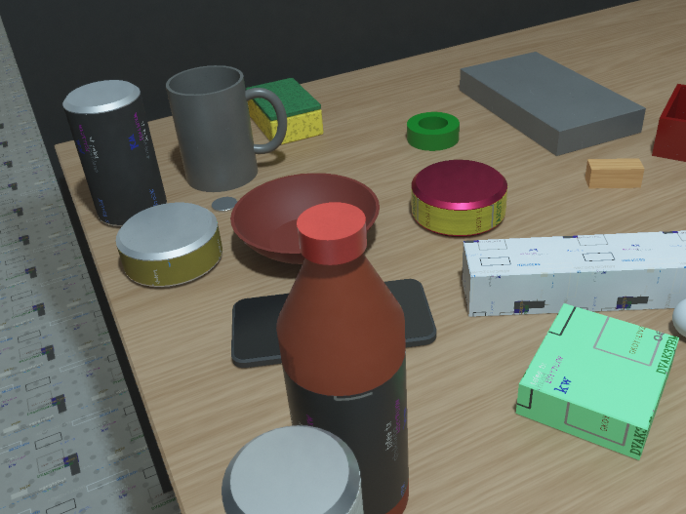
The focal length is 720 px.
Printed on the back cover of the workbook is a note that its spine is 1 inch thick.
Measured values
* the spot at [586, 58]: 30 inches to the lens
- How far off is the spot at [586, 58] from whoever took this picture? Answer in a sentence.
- The spot at [586, 58] has a depth from the camera of 30 inches.
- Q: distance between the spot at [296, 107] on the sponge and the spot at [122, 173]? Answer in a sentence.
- Between the spot at [296, 107] on the sponge and the spot at [122, 173], the distance is 7.1 inches.
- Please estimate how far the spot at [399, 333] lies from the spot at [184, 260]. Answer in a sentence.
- The segment joining the spot at [399, 333] and the spot at [184, 260] has a length of 9.4 inches.
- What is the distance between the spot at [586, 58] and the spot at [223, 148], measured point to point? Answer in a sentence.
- The straight-line distance between the spot at [586, 58] and the spot at [223, 148] is 16.8 inches.
